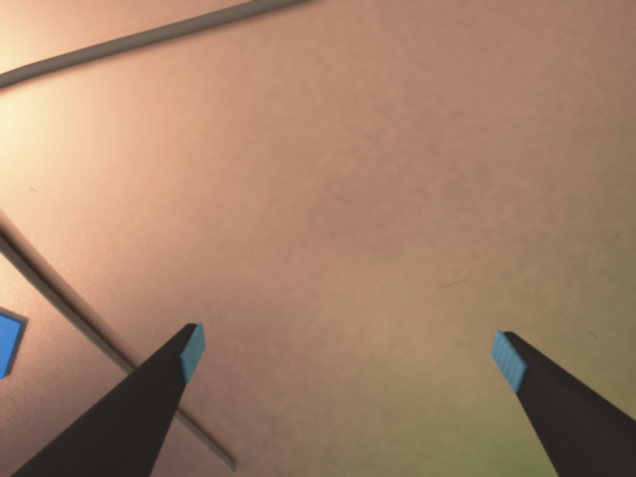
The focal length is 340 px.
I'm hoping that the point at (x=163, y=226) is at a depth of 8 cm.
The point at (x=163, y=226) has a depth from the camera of 17.1 cm.
